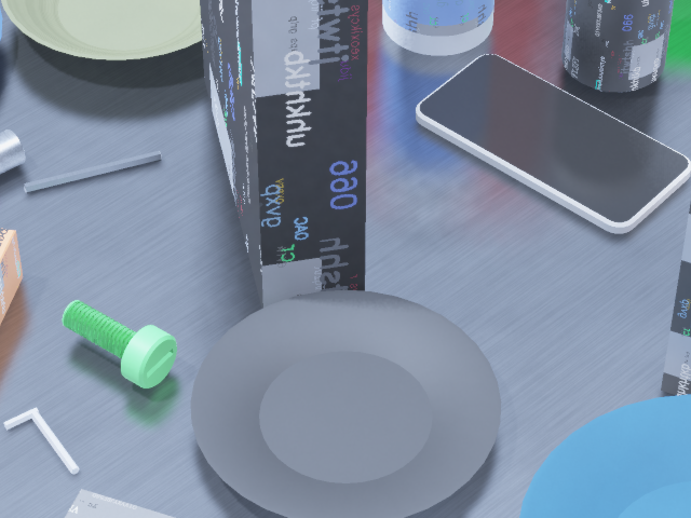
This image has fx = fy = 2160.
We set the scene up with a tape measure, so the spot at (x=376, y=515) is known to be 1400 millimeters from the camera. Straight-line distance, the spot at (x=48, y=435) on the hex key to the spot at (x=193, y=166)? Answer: 286 millimeters.
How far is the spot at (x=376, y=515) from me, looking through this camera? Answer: 1400 millimeters.
